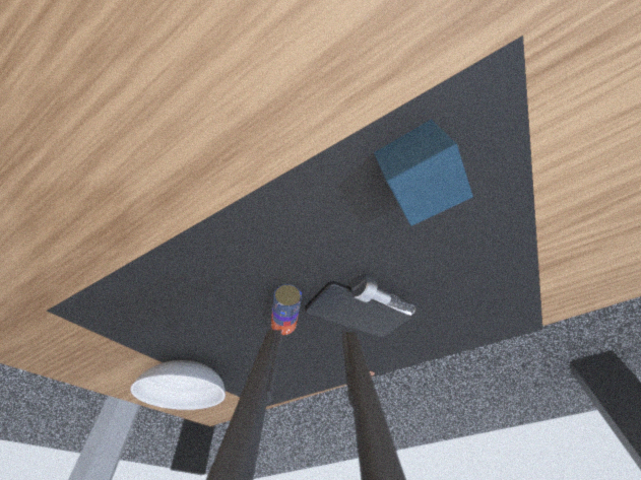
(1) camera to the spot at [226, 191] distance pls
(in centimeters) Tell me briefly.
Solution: The depth at the spot at [226, 191] is 25.2 cm.
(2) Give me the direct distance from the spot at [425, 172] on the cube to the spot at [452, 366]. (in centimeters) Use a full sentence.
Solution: The spot at [425, 172] on the cube and the spot at [452, 366] are 253.7 cm apart.
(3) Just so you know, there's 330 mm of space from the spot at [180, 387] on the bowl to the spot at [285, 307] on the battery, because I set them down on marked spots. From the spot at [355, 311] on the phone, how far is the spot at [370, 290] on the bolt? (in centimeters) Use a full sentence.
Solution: The straight-line distance between the spot at [355, 311] on the phone and the spot at [370, 290] on the bolt is 6.9 cm.
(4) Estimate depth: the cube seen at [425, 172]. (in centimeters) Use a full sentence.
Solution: Along the camera's viewing axis, the cube seen at [425, 172] is 19.4 cm out.
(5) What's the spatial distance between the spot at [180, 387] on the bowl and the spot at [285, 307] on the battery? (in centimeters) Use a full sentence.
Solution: Measured point to point, the spot at [180, 387] on the bowl and the spot at [285, 307] on the battery are 33 cm apart.
